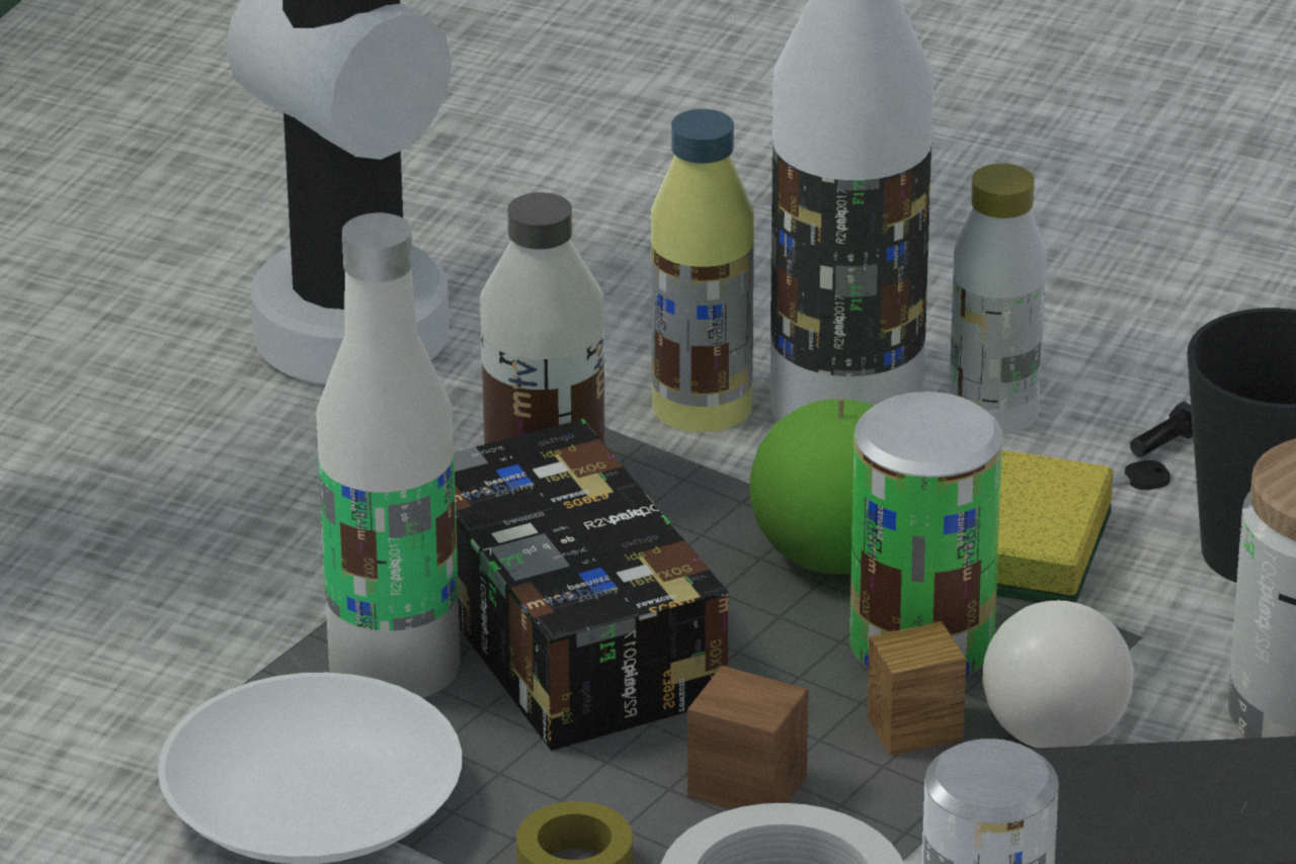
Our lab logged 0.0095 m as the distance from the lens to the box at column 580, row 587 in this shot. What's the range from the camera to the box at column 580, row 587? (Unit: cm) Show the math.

0.0095 m can't be right, so I'll go by the picture.
Actual size ≈ 10.6 cm
Edges: (477, 652), (661, 513)
Size in the image = sqrt((661 - 477)^2 + (652 - 513)^2) = 231 px
Focal length ≈ 4860 px
Distance = focal length * actual size / size in the image = 4860 * 10.6 / 231 = 223.0 cm
